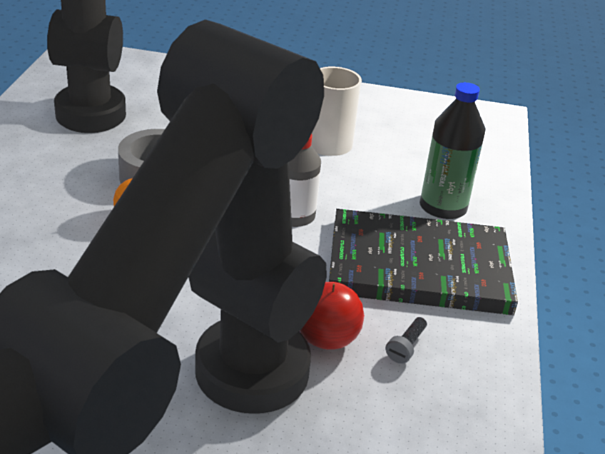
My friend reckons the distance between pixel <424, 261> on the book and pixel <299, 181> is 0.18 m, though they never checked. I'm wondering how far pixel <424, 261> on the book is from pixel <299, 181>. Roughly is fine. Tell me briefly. 0.19 m or so.
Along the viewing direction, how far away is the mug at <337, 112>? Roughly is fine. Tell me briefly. 1.31 m or so.
